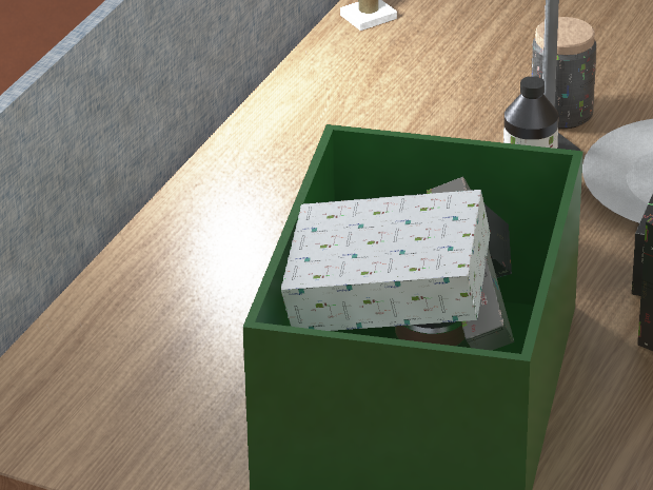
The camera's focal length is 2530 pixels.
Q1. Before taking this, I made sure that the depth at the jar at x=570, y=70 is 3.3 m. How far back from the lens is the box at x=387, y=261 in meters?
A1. 2.71 m

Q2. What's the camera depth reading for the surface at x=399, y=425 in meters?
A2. 2.67 m

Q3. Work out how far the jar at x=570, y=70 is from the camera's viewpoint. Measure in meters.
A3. 3.3 m

